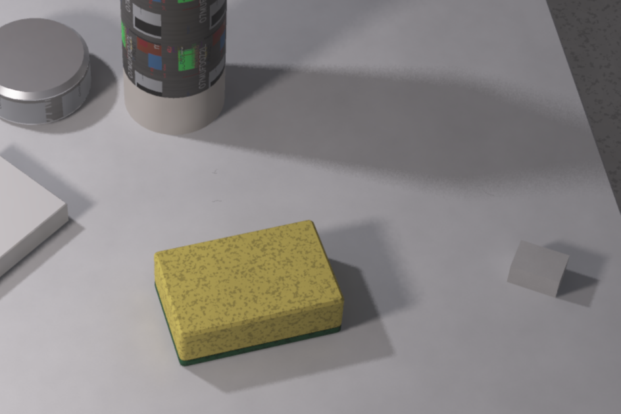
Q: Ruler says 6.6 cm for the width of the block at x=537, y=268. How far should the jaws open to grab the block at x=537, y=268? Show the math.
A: Actual size ≈ 6.6 cm (your figure)
So the width is 6.6 cm.
